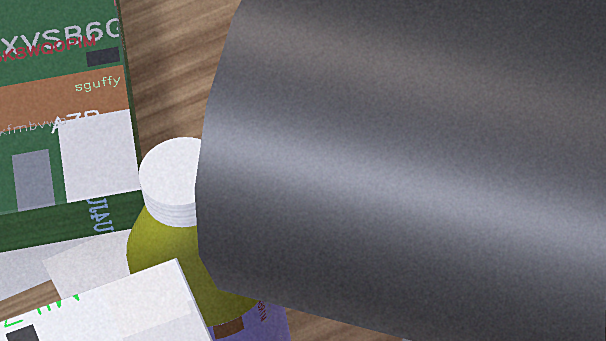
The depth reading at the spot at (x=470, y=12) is 999 millimeters.
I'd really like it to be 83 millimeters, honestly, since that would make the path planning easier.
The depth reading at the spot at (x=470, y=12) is 999 millimeters.
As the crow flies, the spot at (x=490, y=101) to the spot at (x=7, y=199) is 516 millimeters.
